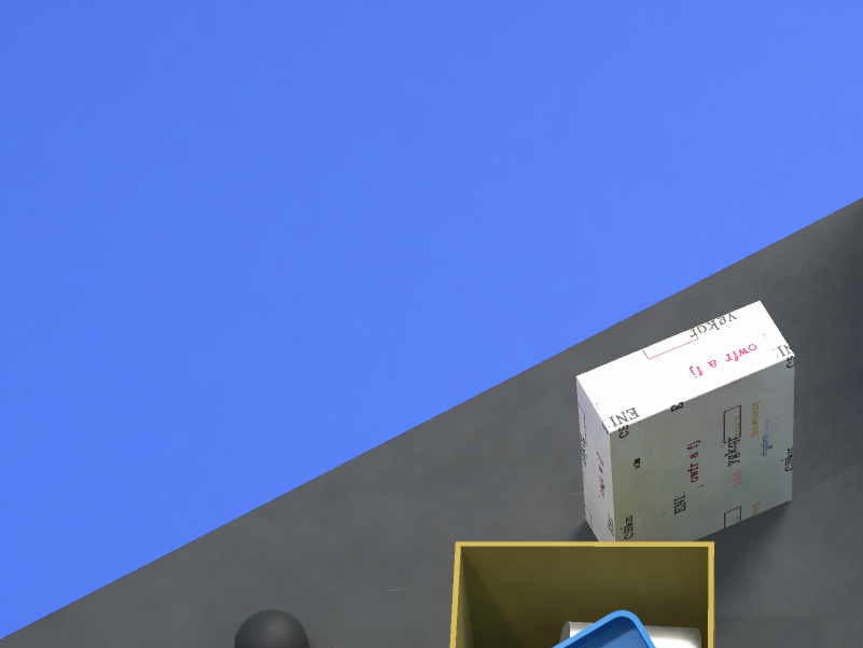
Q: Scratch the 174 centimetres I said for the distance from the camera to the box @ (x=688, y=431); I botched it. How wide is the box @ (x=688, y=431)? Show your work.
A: Distance ≈ 283.4 cm
Edges: (583, 480), (793, 393)
Apparent span = sqrt((793 - 583)^2 + (480 - 393)^2) = 227 px
Focal length ≈ 3520 px
True span = distance * apparent span / focal length = 283.4 * 227 / 3520 = 18.3 cm
